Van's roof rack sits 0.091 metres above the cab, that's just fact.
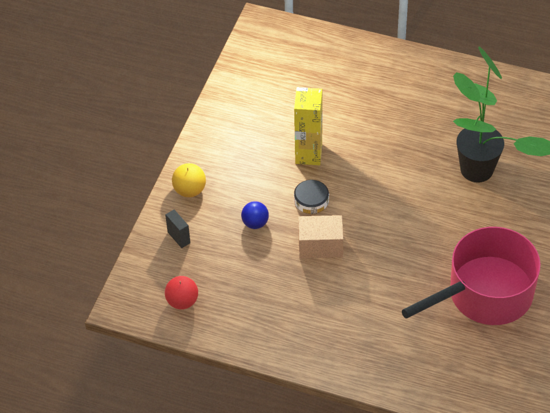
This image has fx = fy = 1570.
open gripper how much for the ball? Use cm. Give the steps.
Distance: about 374.1 cm
Edges: (245, 205), (264, 224)
Size in the image = sqrt((264 - 245)^2 + (224 - 205)^2) = 27 px
Physical size = distance * size in the image / focal length = 374.1 * 27 / 1570 = 6.4 cm
